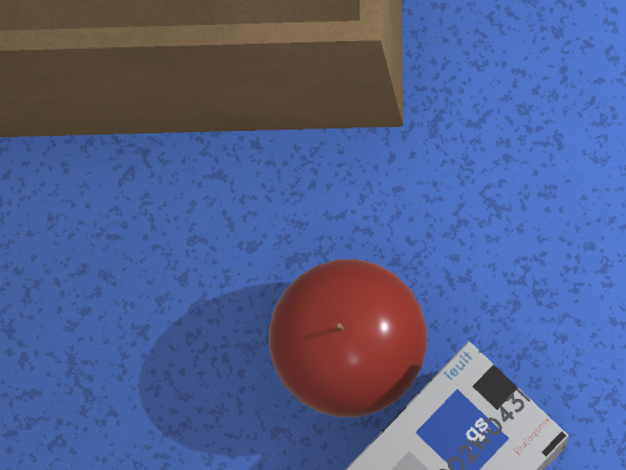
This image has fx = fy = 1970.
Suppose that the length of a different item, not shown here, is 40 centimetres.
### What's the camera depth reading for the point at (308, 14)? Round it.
109 centimetres.

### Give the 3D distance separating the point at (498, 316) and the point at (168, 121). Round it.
20 centimetres.

